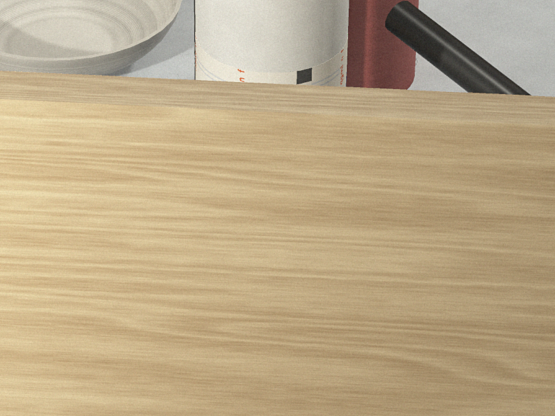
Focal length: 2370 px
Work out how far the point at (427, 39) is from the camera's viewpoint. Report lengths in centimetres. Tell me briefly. 144.3cm, roughly.
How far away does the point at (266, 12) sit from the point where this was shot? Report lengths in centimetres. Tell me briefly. 131.3cm, roughly.
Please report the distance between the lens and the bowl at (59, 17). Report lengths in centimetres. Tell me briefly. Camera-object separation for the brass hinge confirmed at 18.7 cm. About 167.8cm from the camera.
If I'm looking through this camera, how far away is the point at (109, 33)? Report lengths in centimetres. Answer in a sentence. It's 166.1cm away.
